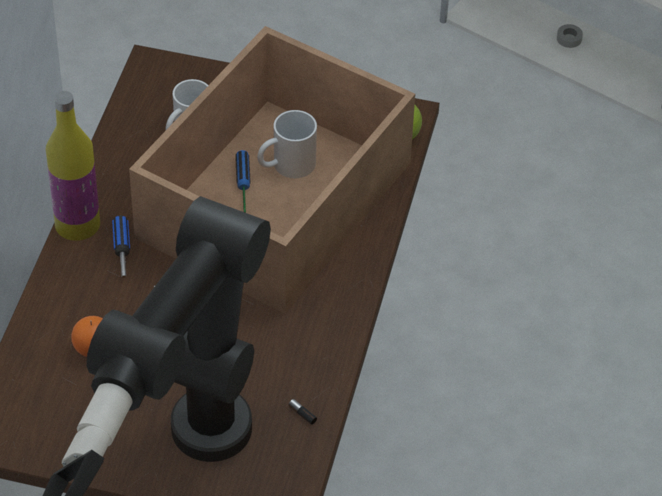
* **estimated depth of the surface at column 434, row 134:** 451 centimetres
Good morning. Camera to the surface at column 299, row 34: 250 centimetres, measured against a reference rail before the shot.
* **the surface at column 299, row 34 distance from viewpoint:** 250 centimetres
